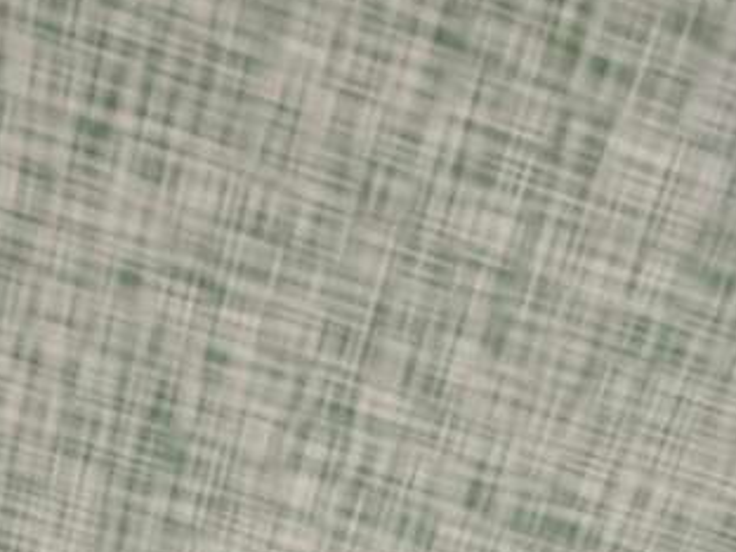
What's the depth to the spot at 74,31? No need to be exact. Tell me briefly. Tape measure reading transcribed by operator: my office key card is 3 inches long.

Estimated at 8 inches.

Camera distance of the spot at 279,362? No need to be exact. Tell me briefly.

Its depth is about 8 inches.

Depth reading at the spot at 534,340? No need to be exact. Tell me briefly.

7 inches or so.

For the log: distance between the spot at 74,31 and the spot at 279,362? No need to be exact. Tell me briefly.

Roughly 3 inches in a straight line.

